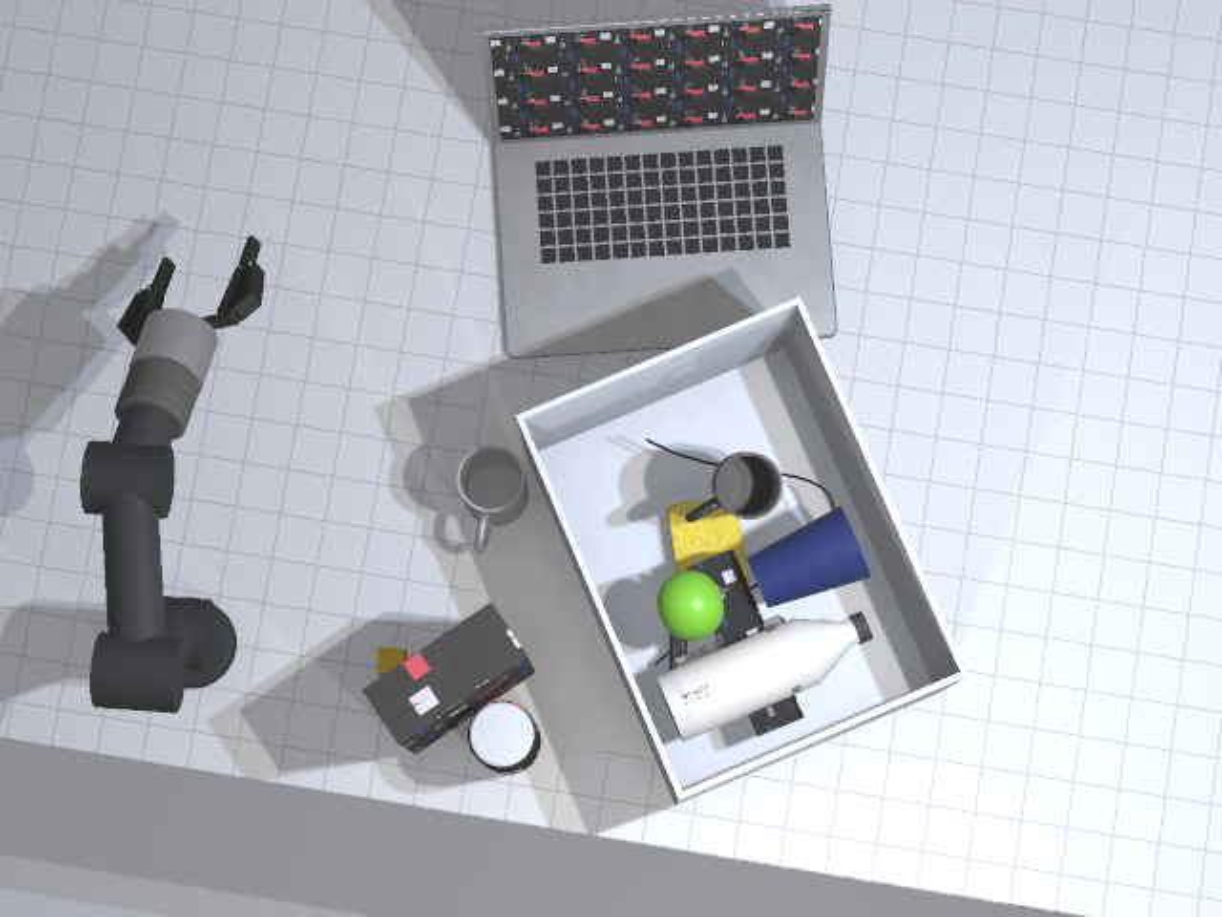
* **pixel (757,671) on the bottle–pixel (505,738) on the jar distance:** 0.25 m
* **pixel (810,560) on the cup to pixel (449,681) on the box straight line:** 0.37 m
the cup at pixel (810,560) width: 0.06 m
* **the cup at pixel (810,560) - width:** 0.06 m
